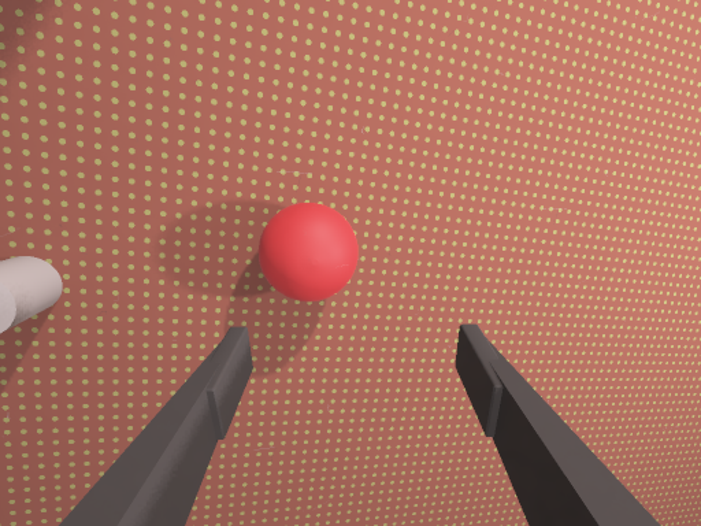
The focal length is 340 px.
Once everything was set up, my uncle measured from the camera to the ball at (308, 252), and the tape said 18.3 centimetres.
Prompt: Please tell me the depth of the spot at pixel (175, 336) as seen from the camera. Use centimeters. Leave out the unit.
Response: 23.6

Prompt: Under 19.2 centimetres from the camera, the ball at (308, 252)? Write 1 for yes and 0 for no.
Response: 1

